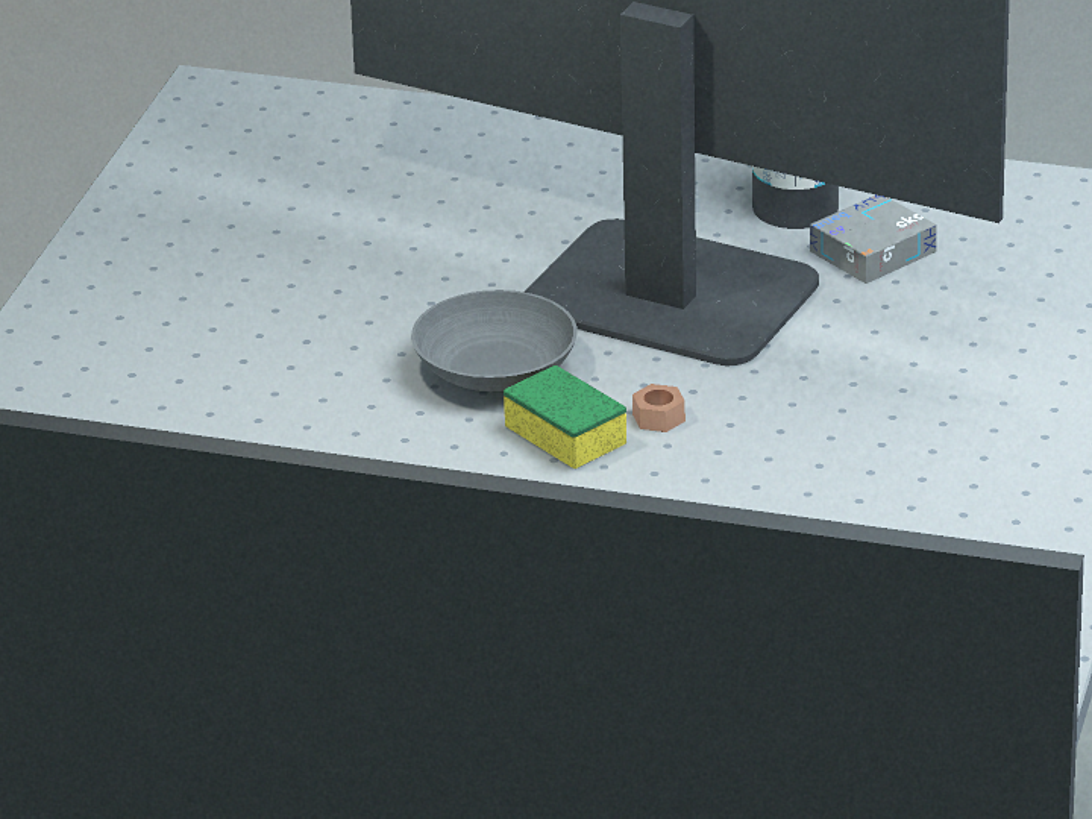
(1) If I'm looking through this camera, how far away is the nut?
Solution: Approximately 12.2 feet
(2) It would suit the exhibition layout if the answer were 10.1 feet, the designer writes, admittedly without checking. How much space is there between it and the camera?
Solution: Approximately 12.2 feet
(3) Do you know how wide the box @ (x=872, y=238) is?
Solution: Approximately 0.3 feet
